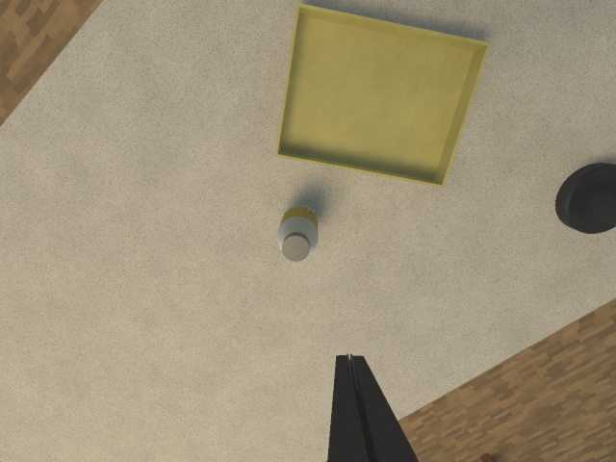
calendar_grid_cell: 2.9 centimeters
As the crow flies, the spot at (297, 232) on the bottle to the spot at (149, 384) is 41.1 centimeters.
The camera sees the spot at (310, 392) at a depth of 54 centimeters.
